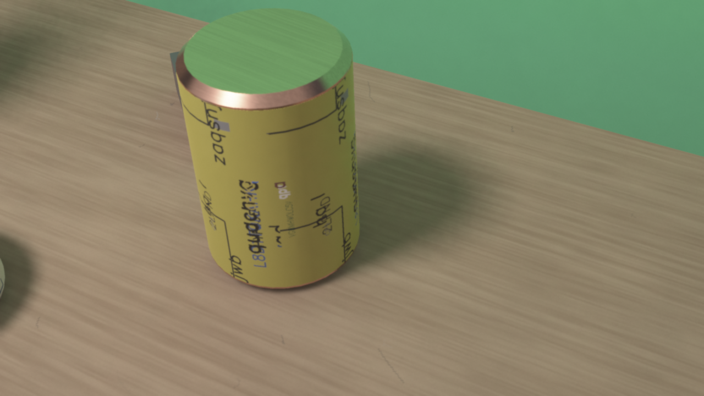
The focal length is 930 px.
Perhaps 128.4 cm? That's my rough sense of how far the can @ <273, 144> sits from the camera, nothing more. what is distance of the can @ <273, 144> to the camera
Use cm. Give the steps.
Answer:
Actual size ≈ 7.1 cm
Opposite edges: (191, 151), (356, 145)
Apparent size = √((356 − 191)² + (151 − 145)²) = 165 px
Distance from the camera = focal length × actual size ÷ apparent size = 930 × 7.1 ÷ 165 = 40.0 cm
